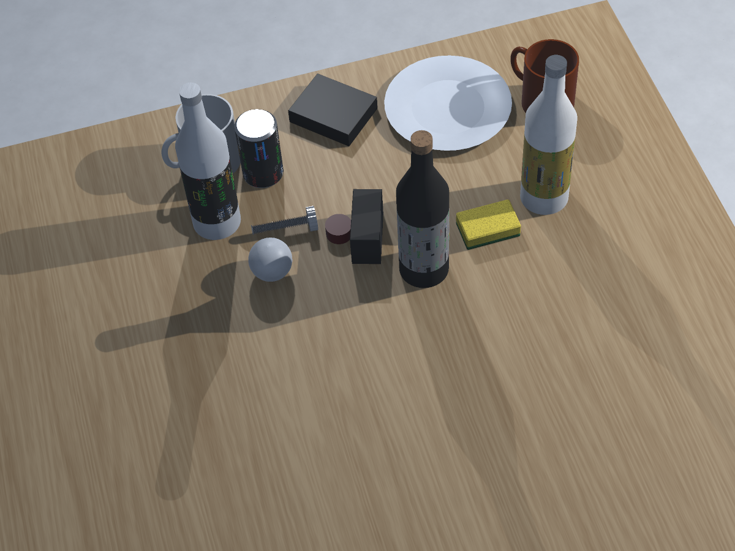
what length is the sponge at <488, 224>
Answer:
~0.09 m
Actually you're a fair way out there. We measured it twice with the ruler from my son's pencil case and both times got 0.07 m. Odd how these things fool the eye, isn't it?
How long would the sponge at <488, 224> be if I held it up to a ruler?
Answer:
0.07 m
